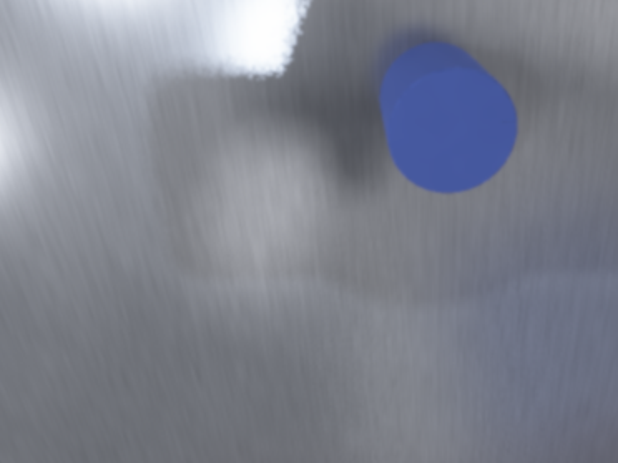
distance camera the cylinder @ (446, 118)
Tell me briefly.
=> 0.108 meters or so.
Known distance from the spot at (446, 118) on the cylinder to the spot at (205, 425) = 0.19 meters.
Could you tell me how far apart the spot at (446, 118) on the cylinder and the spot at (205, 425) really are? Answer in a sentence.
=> It comes to 0.19 meters.
